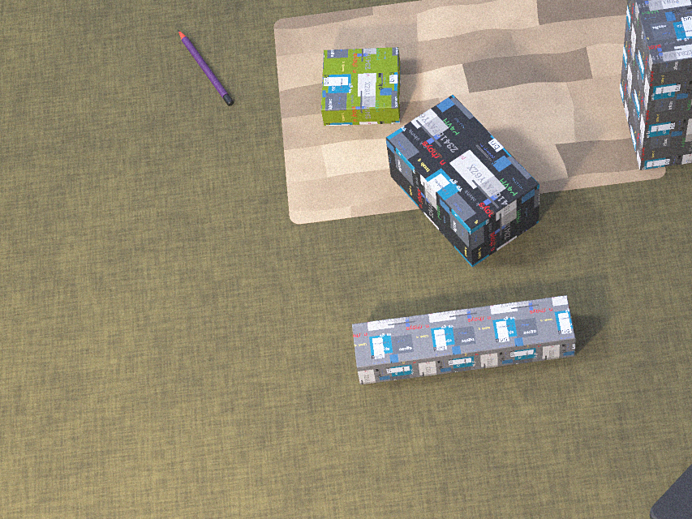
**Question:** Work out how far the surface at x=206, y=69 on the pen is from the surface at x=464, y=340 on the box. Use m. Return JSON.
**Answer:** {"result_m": 0.42}

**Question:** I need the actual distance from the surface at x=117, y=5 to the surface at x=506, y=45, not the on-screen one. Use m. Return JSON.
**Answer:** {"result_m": 0.41}

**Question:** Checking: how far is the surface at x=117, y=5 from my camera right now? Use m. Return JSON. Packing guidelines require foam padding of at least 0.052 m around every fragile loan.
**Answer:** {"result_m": 1.66}

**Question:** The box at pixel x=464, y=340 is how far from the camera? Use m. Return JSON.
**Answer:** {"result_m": 1.38}

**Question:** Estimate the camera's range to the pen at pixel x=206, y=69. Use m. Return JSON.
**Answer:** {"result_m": 1.59}

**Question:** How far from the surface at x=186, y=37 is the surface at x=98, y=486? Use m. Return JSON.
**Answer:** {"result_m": 0.49}

